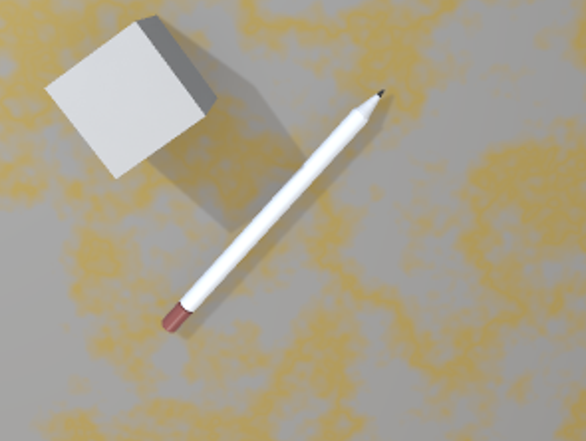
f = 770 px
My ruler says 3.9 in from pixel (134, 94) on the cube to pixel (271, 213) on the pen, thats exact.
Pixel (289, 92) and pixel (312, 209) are 2.5 in apart.
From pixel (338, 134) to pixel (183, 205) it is 3.6 in.
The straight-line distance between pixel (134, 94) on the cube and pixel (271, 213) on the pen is 3.9 in.
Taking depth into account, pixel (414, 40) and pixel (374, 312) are 5.8 in apart.
